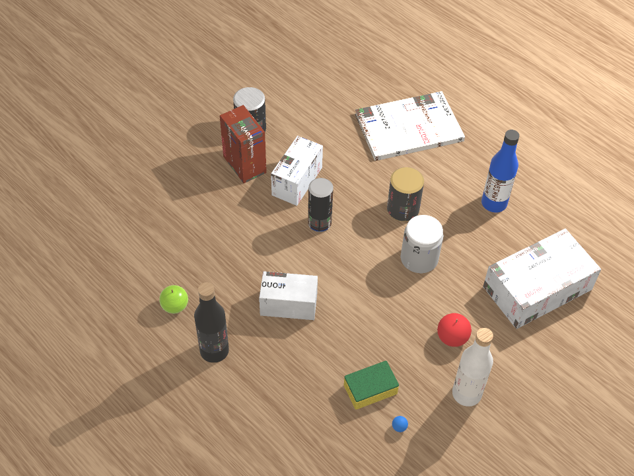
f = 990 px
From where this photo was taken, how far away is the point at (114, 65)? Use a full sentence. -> Along the camera's viewing axis, the point at (114, 65) is 251 centimeters out.
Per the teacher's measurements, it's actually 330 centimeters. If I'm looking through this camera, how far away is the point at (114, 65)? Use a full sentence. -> The point at (114, 65) has a depth from the camera of 330 centimeters.
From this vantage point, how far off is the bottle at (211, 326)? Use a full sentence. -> Relative to the camera, the bottle at (211, 326) sits at a depth of 251 centimeters.
